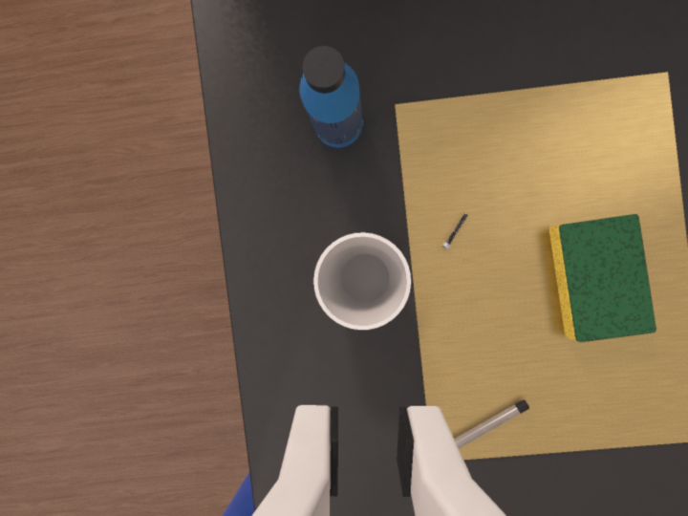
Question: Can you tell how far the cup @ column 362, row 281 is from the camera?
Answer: 531 millimeters.

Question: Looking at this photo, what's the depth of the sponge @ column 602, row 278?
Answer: 484 millimeters.

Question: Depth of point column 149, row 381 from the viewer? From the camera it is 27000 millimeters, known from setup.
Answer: 27000 millimeters can't be right. It looks like about 1471 millimeters.

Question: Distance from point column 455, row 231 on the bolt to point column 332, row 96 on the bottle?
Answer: 189 millimeters.

